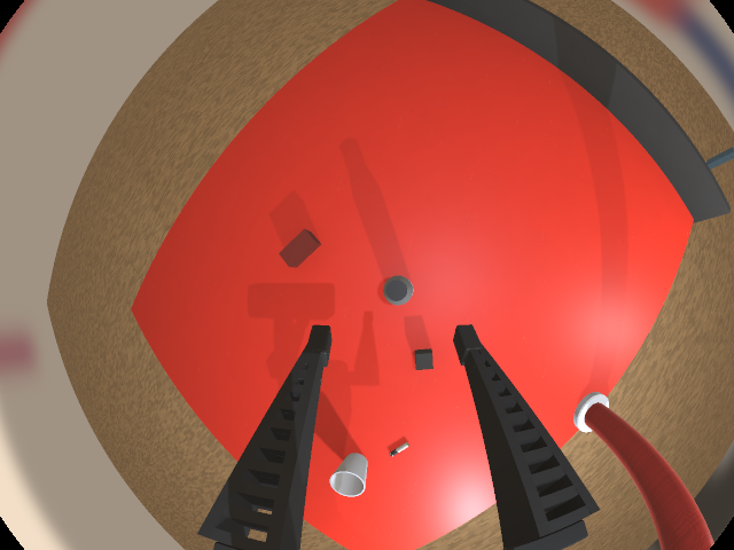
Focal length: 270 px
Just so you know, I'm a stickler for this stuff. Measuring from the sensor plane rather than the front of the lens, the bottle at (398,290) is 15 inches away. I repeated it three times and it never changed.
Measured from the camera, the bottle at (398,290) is 15 inches away.
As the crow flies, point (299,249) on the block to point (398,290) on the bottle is 8.1 inches.
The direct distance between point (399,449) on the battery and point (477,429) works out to 6.2 inches.
